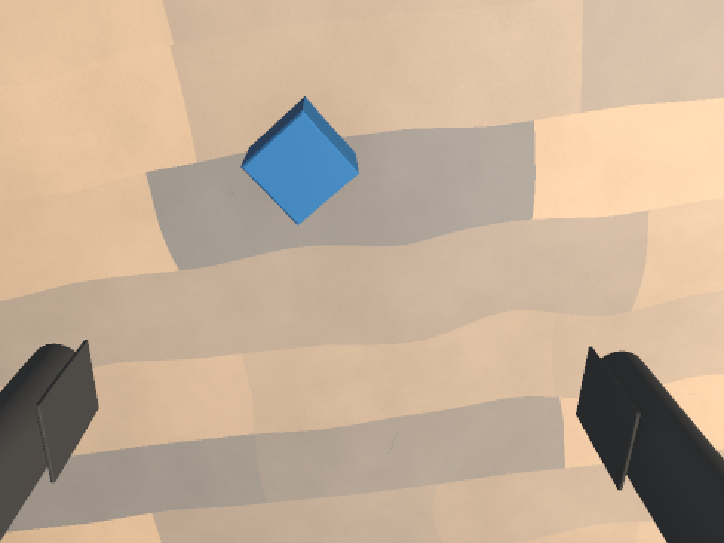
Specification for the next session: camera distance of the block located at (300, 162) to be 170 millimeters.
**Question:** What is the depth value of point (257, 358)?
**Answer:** About 283 millimeters from the camera.

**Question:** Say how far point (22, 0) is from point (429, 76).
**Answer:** The distance is about 149 millimeters.

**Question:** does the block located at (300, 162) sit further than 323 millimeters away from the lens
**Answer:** No.

